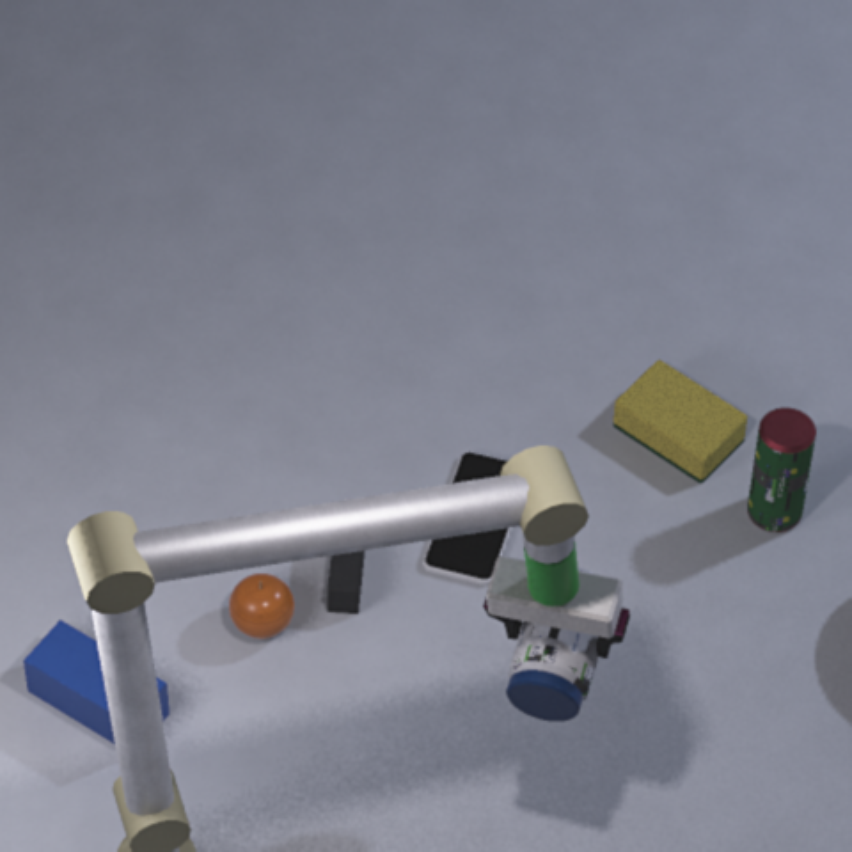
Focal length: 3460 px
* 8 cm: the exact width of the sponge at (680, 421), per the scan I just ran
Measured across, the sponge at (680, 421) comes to 8 cm.
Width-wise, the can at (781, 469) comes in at 5 cm.
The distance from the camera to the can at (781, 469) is 322 cm.
